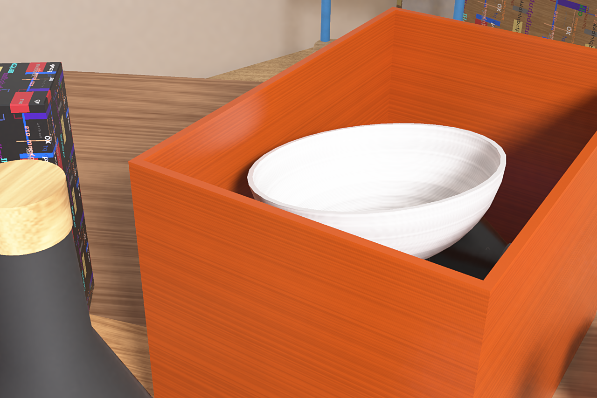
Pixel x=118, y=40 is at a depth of 3.058 m.
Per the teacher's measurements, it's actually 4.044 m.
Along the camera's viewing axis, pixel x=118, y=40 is 4.044 m out.
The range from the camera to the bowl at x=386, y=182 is 0.722 m.
